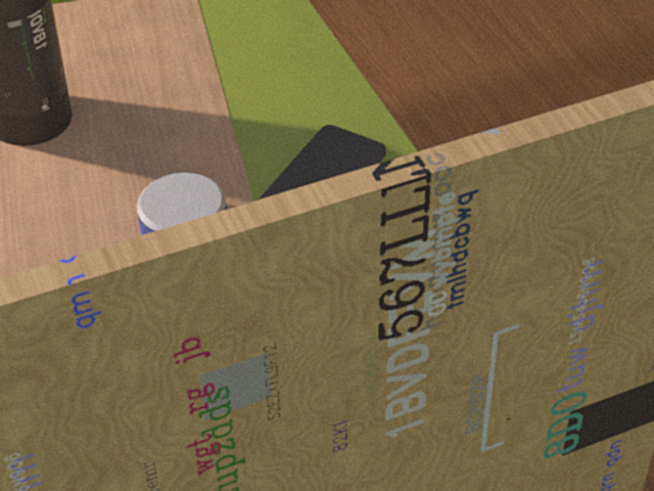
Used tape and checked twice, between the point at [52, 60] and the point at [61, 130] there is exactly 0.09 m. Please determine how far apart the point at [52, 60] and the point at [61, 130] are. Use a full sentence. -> In the real scene, the point at [52, 60] and the point at [61, 130] are separated by 0.09 m, point to point.
